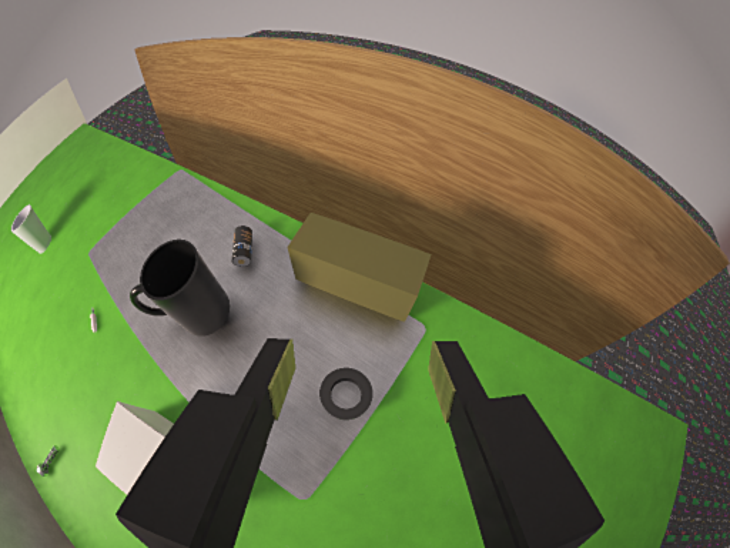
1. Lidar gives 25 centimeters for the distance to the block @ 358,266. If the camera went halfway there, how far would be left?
It works out to 12.5 centimeters.
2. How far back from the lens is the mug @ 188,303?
In camera coordinates, the mug @ 188,303 has a depth of 21.2 centimeters.
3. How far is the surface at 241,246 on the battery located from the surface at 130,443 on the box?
Going straight from the surface at 241,246 on the battery to the surface at 130,443 on the box covers 22.4 centimeters.
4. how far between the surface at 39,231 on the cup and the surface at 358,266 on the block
Between the surface at 39,231 on the cup and the surface at 358,266 on the block, the distance is 55.6 centimeters.
